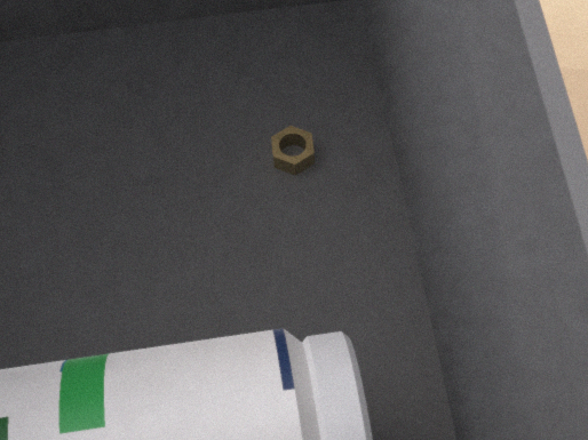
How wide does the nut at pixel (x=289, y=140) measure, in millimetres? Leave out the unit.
16
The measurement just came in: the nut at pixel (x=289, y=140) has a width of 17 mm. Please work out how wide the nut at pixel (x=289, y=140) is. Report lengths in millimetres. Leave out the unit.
17
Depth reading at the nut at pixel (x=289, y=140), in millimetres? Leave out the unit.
570
